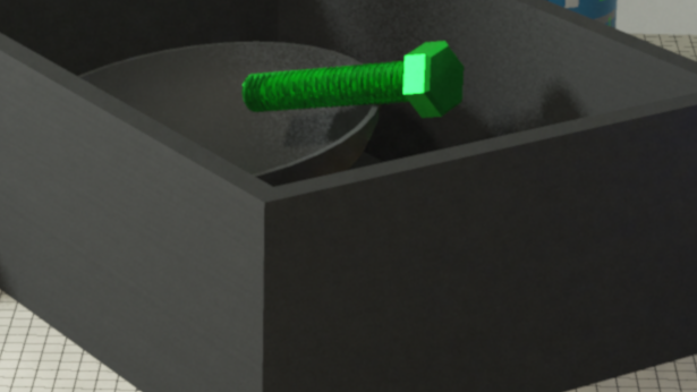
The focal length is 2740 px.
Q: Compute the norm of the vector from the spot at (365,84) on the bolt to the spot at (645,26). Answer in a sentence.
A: The vector from the spot at (365,84) on the bolt to the spot at (645,26) has a length of 111 inches.
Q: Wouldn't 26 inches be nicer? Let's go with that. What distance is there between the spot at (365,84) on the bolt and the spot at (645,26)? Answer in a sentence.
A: Measured in 3D, the distance from the spot at (365,84) on the bolt to the spot at (645,26) is 111 inches.
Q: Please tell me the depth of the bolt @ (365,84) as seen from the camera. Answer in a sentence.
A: The distance between the lens and the bolt @ (365,84) is 52 inches.
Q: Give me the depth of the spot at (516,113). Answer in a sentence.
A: The camera is separated from the spot at (516,113) by 53 inches.
